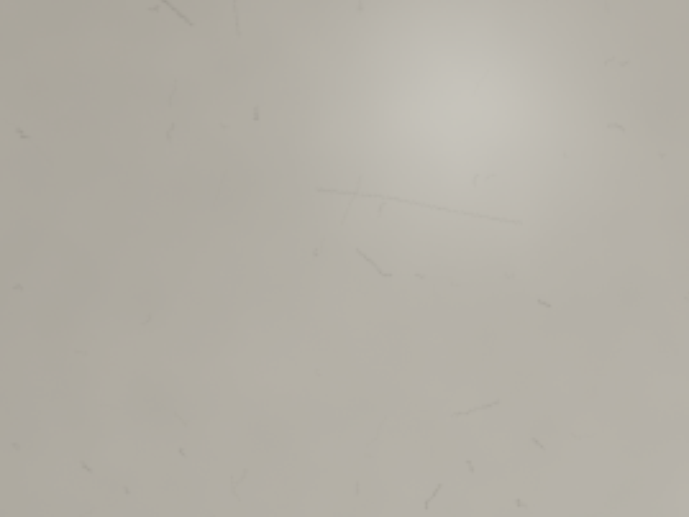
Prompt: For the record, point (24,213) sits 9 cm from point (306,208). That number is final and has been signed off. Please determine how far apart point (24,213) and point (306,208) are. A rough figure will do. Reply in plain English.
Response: The stated value is 9 cm.

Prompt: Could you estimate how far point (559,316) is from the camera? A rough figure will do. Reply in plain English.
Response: It's 37 cm away.

